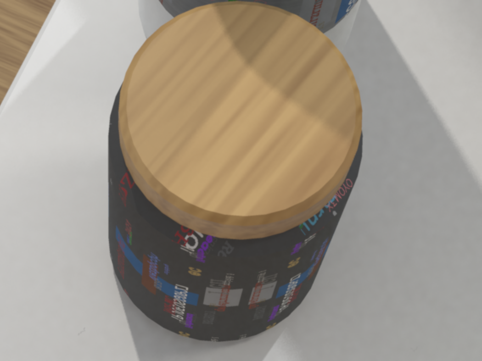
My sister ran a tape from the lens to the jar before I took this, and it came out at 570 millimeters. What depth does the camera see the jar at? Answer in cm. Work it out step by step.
Distance = 57.0 cm (your figure)
There's nothing to calculate: the depth is 57.0 cm.
